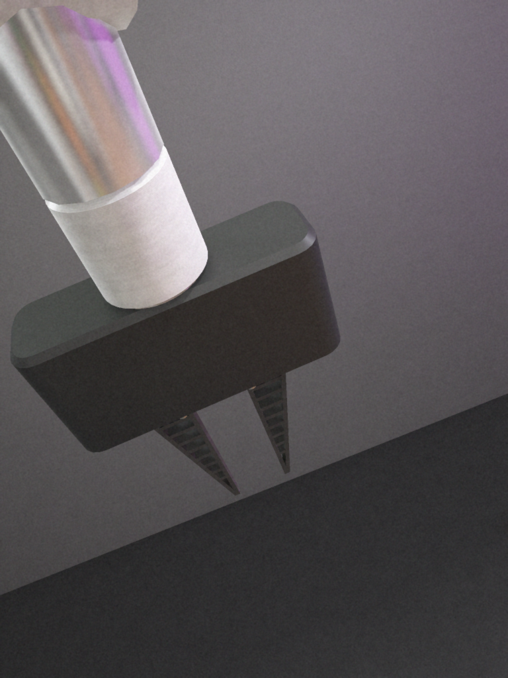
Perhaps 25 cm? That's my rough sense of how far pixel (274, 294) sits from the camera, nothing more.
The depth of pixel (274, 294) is 22 cm.
